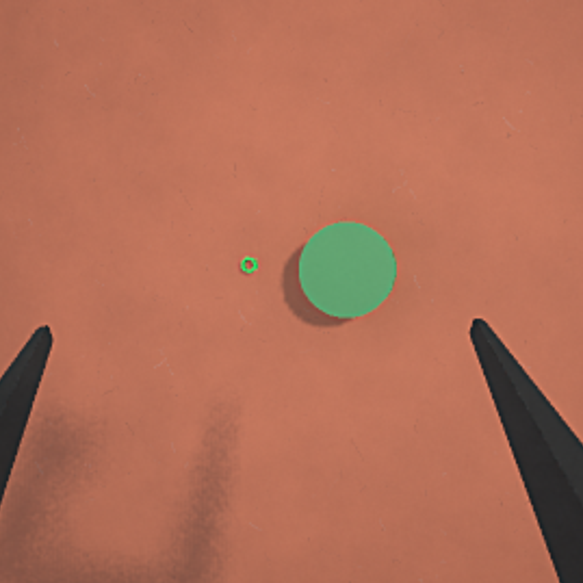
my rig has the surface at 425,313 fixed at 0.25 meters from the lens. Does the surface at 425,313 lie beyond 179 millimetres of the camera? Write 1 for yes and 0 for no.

1

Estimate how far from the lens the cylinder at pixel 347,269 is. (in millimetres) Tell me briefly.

234 millimetres.

